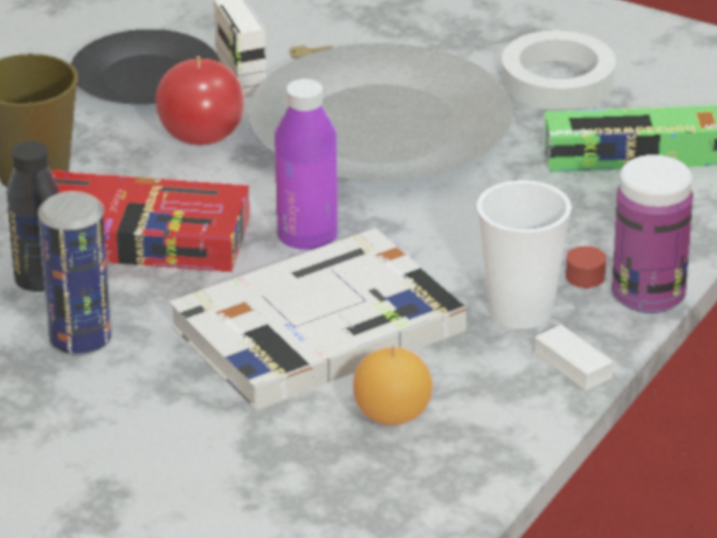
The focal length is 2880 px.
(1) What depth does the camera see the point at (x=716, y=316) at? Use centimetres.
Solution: 396
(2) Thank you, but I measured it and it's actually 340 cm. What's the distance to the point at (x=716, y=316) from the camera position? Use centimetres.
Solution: 340
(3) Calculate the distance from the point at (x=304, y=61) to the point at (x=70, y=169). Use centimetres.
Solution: 23
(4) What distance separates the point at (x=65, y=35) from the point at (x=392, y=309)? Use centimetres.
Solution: 51
